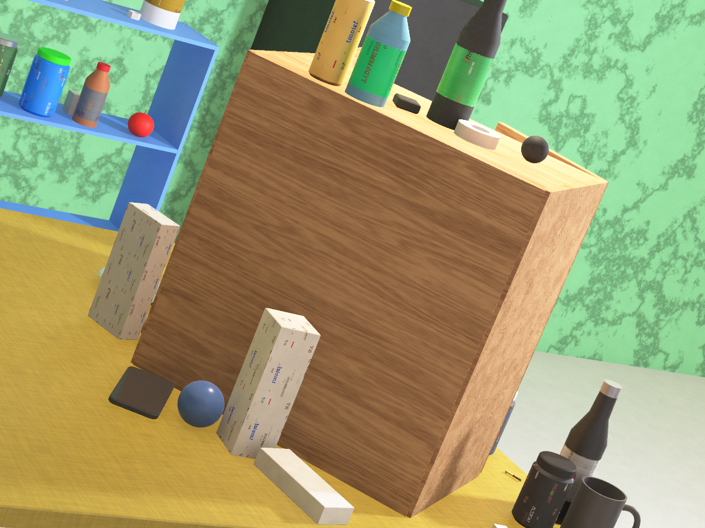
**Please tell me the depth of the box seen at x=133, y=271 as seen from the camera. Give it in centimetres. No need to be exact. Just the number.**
265

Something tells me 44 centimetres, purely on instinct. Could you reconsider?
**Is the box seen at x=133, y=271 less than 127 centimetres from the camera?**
no

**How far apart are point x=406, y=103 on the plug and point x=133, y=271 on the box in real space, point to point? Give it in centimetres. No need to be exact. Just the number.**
51

